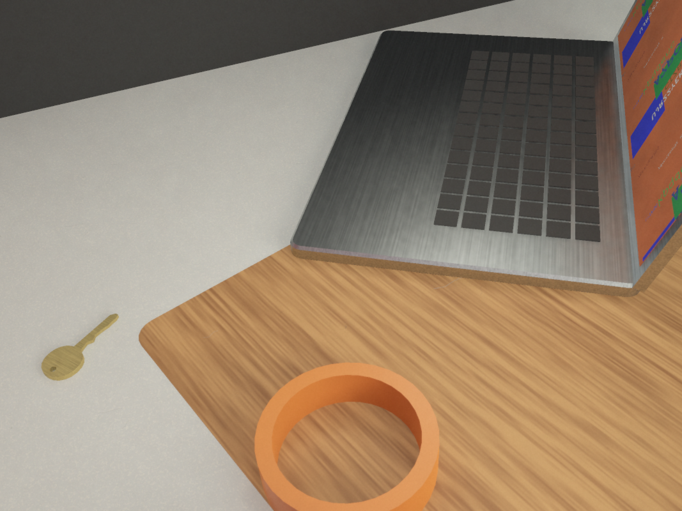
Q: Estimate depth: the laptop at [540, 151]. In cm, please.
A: Depth: 56.1 cm.
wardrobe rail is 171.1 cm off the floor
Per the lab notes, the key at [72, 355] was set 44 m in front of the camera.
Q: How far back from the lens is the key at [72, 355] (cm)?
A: Roughly 44.5 cm. The 44 m figure must have the wrong number or unit.
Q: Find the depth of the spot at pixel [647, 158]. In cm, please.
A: Roughly 49.6 cm.
